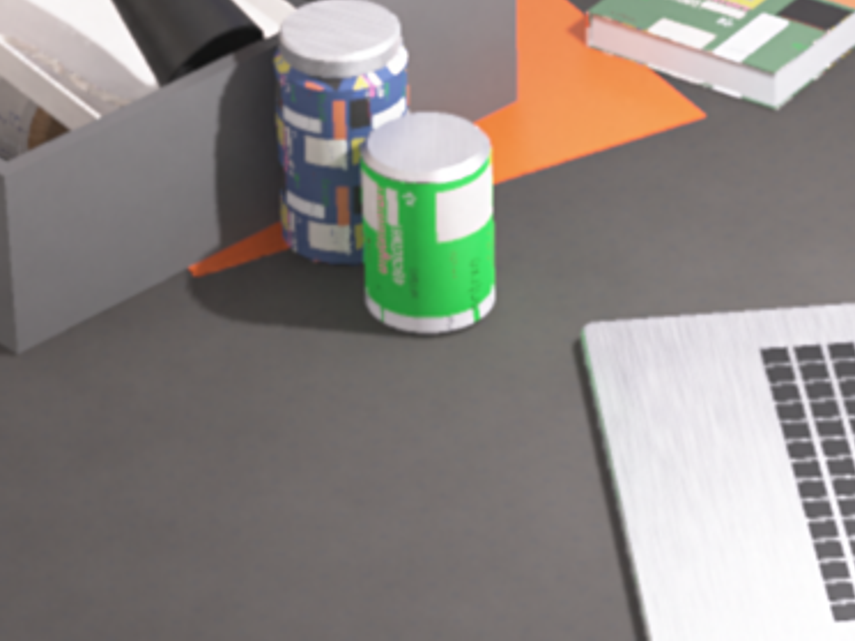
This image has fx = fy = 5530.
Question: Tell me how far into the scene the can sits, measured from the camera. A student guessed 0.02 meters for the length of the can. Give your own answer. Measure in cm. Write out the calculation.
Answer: Actual size ≈ 12.7 cm
Opposite edges: (424, 113), (430, 333)
Apparent size = √((430 - 424)² + (333 - 113)²) = 220 px
Depth = focal length · actual size / apparent size = 5530 · 12.7 / 220 = 319.2 cm
